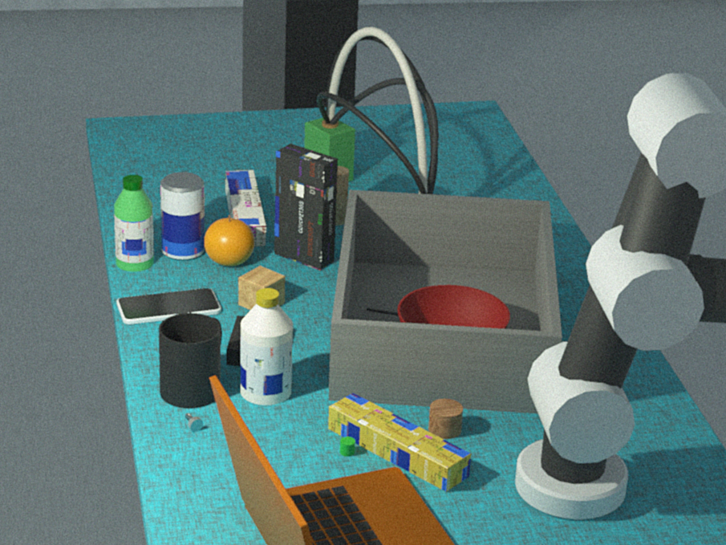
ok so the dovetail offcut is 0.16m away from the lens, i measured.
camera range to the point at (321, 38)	3.6m
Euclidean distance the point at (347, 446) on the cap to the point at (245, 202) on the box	0.7m
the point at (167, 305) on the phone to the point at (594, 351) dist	0.7m
